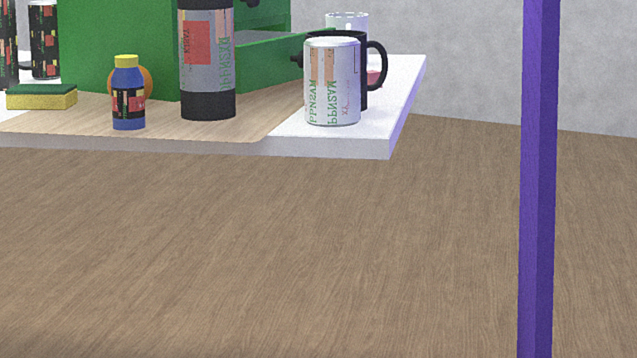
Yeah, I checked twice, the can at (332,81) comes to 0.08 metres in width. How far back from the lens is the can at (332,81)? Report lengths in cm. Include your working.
Physical size: about 8.0 cm (given)
Endpoints: (303, 82), (360, 82)
Apparent size = 360 - 303 = 57 px
Focal length: about 1020 px
Distance = focal length * physical size / apparent size = 1020 * 8.0 / 57 = 143.2 cm
